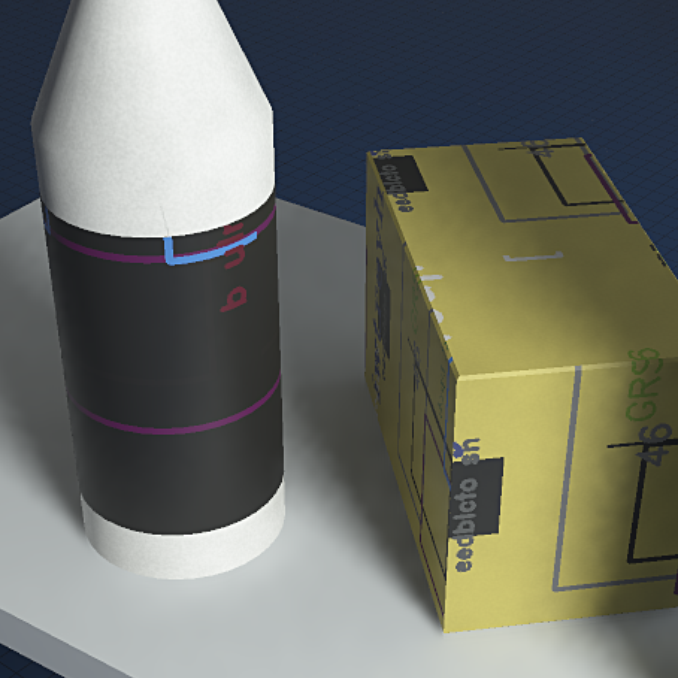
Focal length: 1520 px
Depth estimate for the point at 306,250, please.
Close to 55.1 cm.
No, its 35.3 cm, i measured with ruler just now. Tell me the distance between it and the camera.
35.3 cm from the camera.
